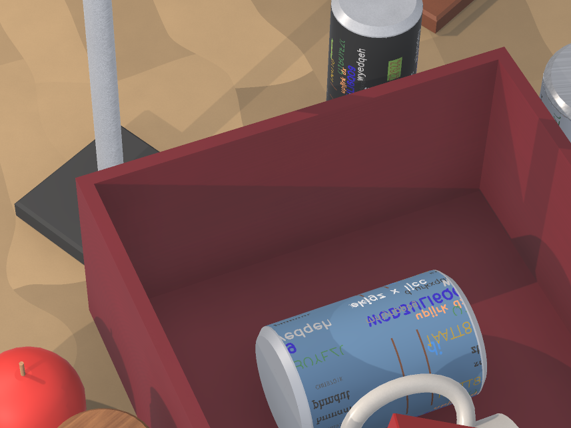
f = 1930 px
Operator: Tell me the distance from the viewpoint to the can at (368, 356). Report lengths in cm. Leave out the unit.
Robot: 102.8
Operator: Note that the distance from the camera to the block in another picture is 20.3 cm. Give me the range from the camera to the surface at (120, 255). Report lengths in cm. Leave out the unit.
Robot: 100.8
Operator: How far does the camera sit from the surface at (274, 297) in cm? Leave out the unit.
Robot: 113.9
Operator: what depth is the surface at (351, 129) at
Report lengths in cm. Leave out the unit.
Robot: 109.5
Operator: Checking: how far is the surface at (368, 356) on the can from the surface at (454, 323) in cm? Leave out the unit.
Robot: 5.2
